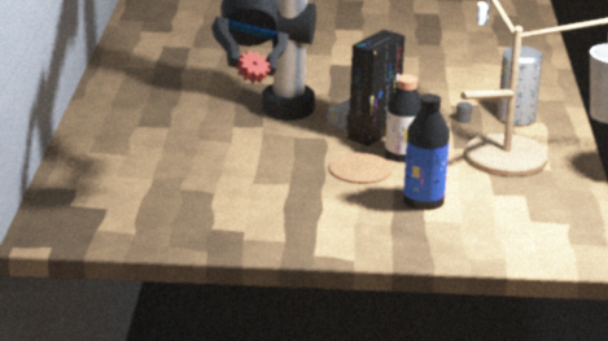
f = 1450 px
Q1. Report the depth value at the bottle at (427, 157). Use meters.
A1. 2.1 m

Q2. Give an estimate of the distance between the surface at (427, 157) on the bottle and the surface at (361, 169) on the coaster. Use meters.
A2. 0.17 m

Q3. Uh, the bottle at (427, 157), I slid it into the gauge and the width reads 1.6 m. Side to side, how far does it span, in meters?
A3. About 0.06 m, going by the photo. Is 1.6 m a typo?

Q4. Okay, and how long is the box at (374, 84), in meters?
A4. 0.18 m

